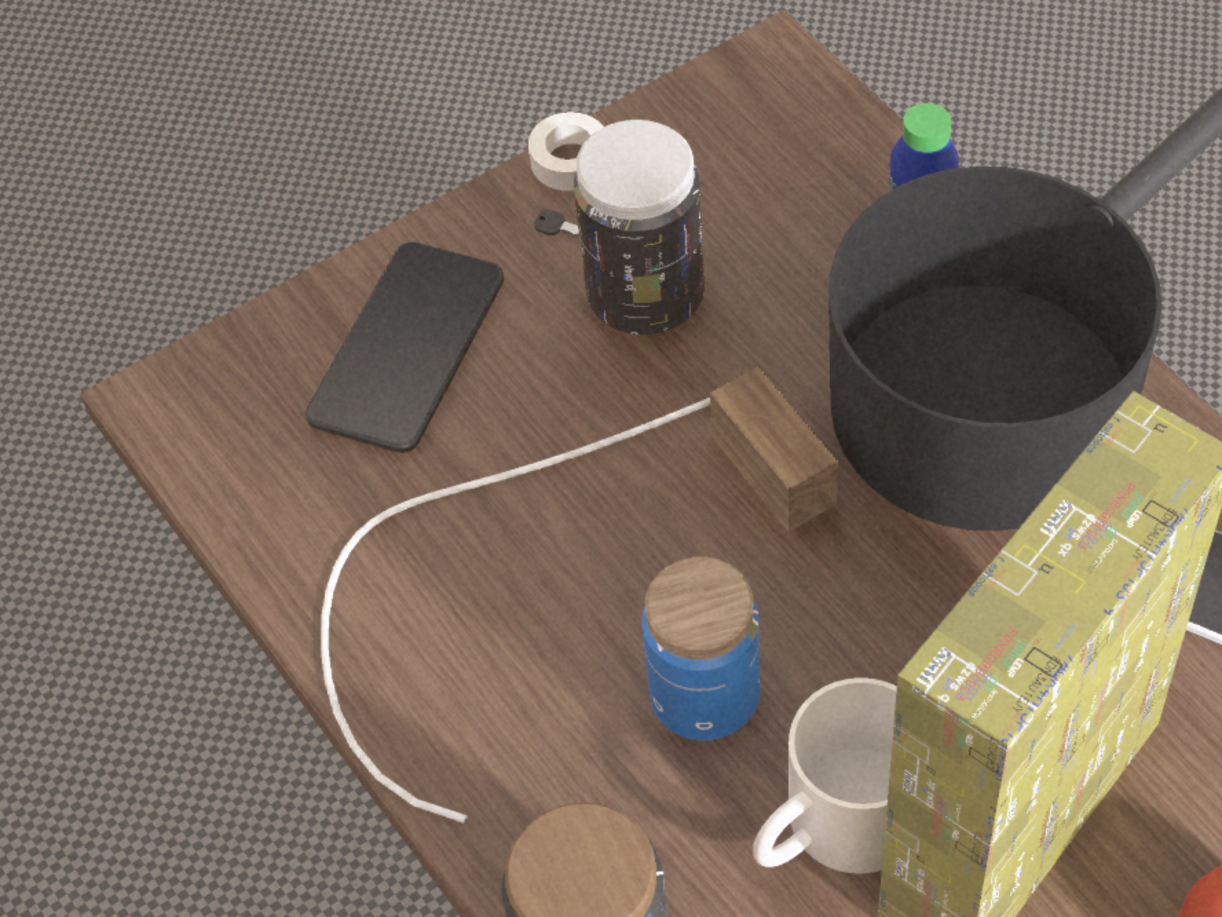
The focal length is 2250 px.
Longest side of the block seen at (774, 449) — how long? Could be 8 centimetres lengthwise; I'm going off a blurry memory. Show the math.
Depth ≈ 138.2 cm
Edge pixels: (723, 385), (823, 510)
Size in the image = √((823 − 723)² + (510 − 385)²) = 160 px
Real size = depth × size in the image / focal length = 138.2 × 160 / 2250 = 9.8 cm
